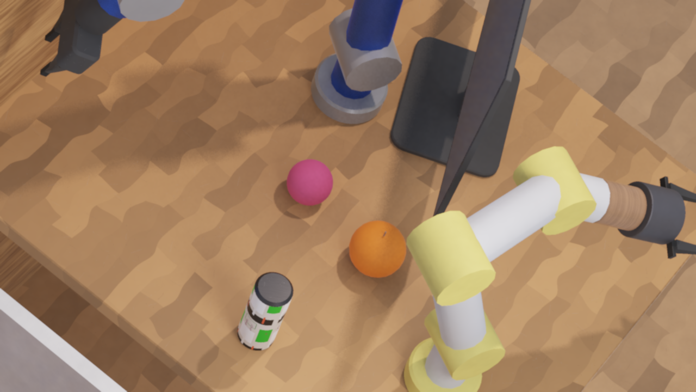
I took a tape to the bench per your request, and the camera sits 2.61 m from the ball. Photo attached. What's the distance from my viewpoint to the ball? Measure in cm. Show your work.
Distance from the camera ≈ 261.0 cm (as stated)
There's nothing to calculate: the depth is 261.0 cm.
